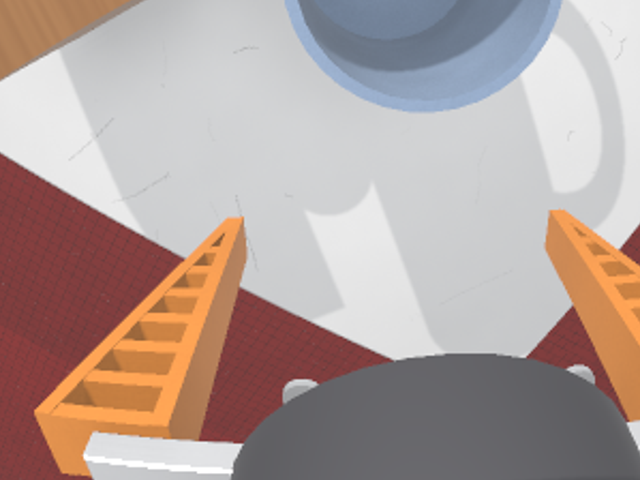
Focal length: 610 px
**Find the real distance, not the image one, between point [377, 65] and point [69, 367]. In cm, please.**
about 107.4cm

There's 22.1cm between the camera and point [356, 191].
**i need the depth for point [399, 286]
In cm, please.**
about 24.1cm

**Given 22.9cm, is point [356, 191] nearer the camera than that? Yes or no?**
yes

